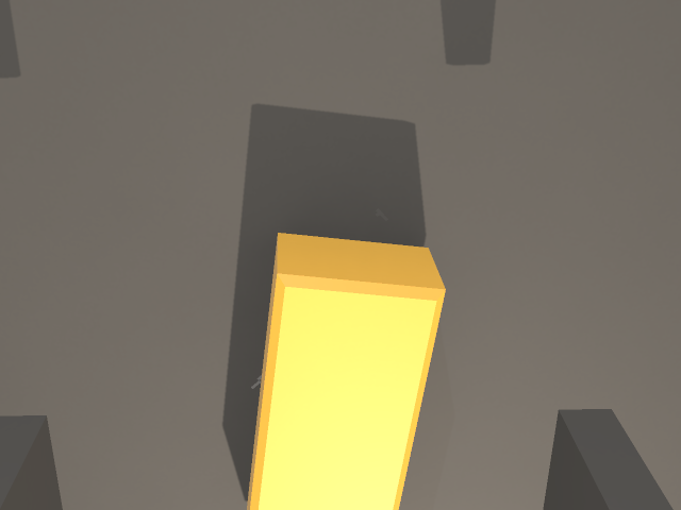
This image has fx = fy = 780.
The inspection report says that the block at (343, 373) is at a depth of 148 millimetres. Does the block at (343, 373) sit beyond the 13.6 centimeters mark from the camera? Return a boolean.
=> true
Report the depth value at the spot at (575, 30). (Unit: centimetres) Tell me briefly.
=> The range from the camera to the spot at (575, 30) is 14.7 centimeters.
